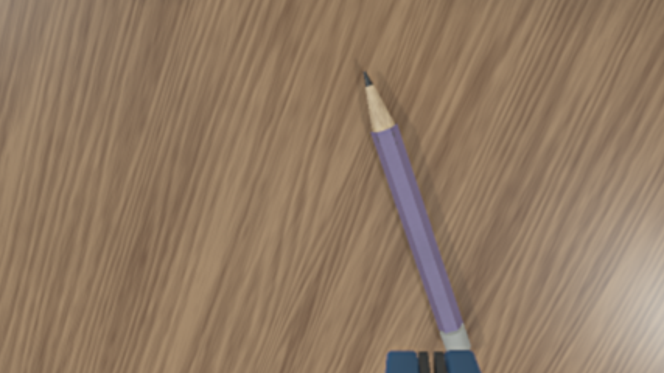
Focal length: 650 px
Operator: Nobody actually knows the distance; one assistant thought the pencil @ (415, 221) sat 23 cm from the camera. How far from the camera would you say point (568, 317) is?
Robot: 23 cm
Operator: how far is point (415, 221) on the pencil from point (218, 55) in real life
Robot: 9 cm
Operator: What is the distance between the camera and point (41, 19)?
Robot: 22 cm
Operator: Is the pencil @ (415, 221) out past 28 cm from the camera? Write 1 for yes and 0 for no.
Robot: 0
